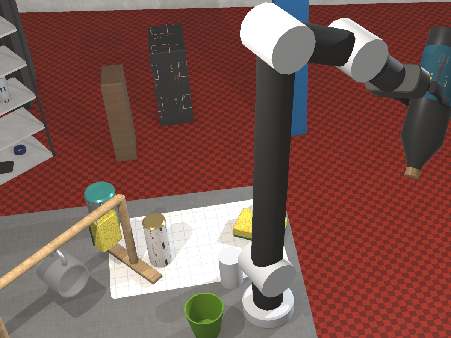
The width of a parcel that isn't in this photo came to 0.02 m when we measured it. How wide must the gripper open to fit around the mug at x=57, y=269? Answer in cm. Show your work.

Depth ≈ 156.1 cm
Endpoints: (45, 258), (82, 288)
Size in pixels = √((82 - 45)² + (288 - 258)²) = 48 px
Focal length ≈ 740 px
True size = depth × size in pixels / focal length = 156.1 × 48 / 740 = 10.1 cm
